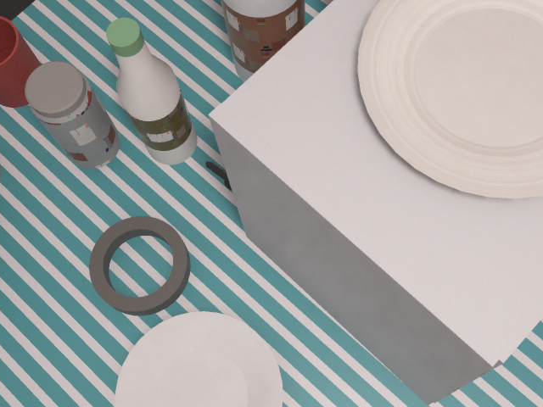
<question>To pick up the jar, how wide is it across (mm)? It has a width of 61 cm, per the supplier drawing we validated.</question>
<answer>61 cm can't be right. It looks like about 61 millimetres.</answer>
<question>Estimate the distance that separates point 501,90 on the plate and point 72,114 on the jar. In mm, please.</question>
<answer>424 millimetres</answer>
